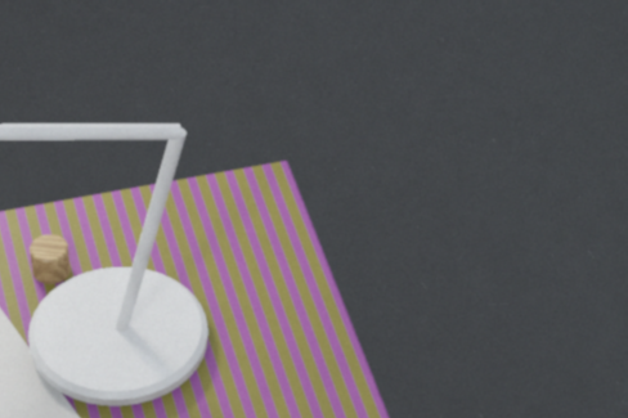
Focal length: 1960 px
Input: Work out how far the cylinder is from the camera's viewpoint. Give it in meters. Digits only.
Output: 1.73
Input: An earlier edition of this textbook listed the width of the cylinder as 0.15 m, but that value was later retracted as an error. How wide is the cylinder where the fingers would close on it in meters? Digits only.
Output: 0.03
